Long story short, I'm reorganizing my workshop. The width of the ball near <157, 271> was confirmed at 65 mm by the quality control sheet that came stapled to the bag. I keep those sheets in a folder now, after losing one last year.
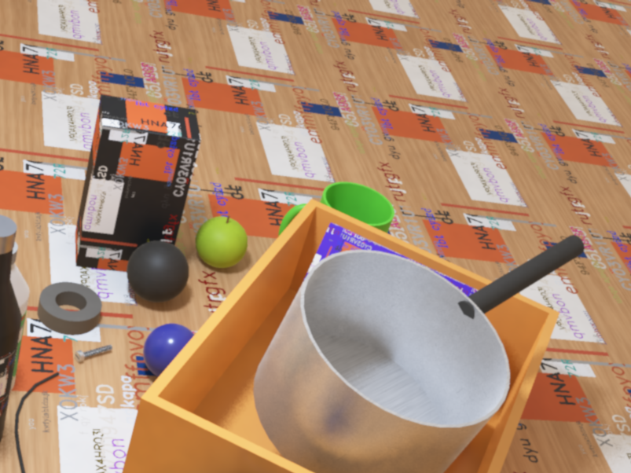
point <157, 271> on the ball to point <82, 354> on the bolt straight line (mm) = 127
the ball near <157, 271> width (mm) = 65
